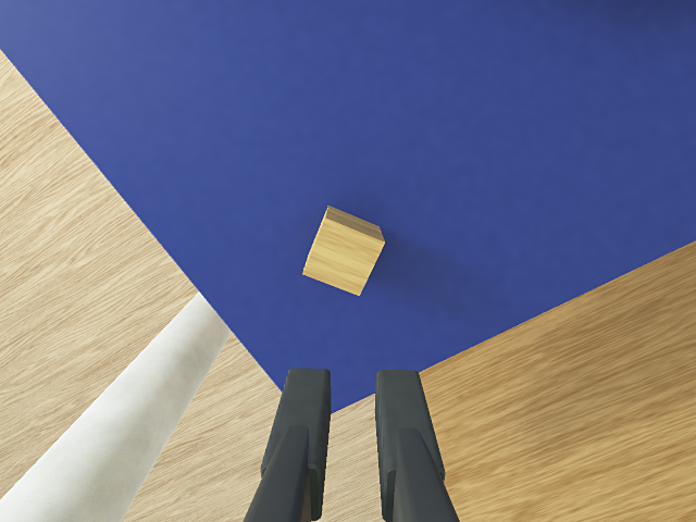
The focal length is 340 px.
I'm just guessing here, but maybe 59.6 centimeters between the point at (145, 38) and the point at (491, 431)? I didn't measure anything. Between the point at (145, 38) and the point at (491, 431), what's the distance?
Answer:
50.1 centimeters
